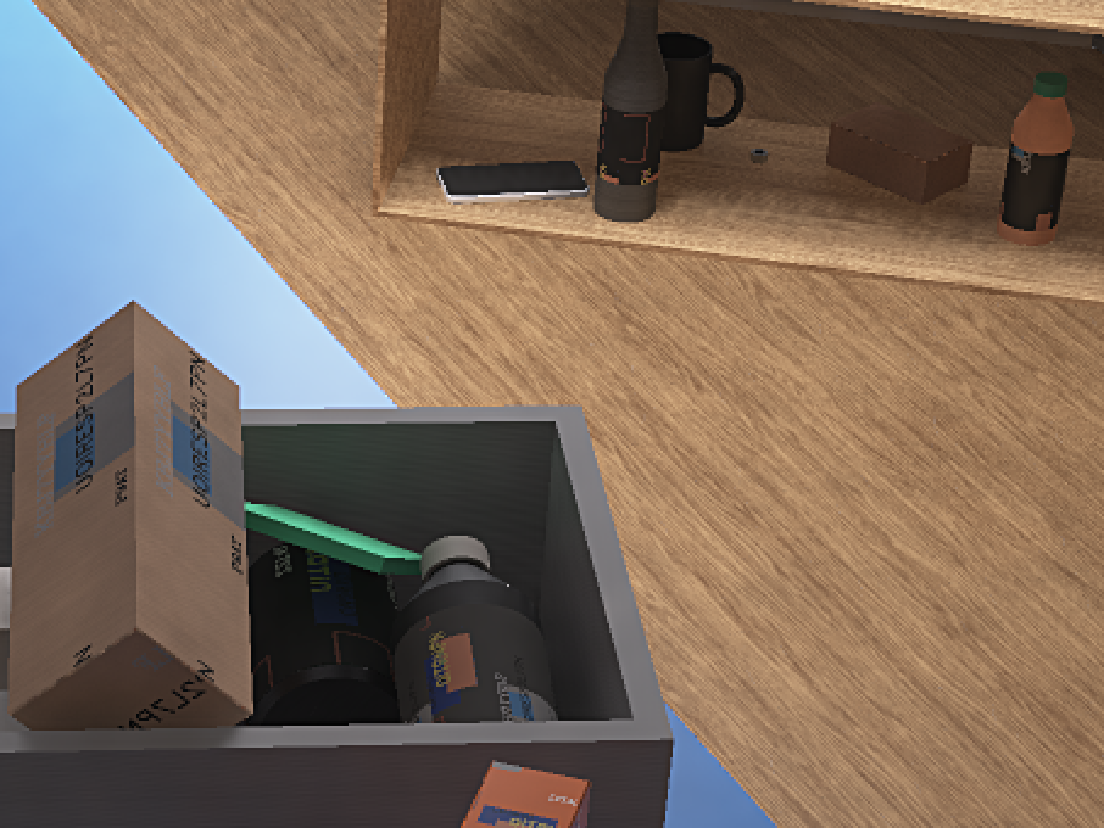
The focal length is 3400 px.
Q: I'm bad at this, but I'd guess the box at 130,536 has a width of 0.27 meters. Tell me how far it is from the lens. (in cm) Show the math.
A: Physical size ~ 9.6 cm
Endpoints: (13, 515), (244, 515)
Size in pixels = 244 - 13 = 231 px
Distance = focal length * physical size / size in pixels = 3400 * 9.6 / 231 = 141.3 cm
